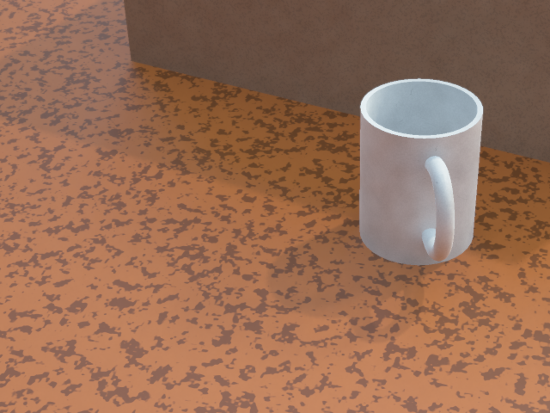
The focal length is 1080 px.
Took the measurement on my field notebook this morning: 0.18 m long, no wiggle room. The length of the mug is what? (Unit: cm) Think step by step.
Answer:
Depth ~ 63.3 cm
Edge pixels: (420, 264), (421, 79)
Size in pixels = sqrt((421 - 420)**2 + (264 - 79)**2) = 185 px
True size = depth * size in pixels / focal length = 63.3 * 185 / 1080 = 10.8 cm
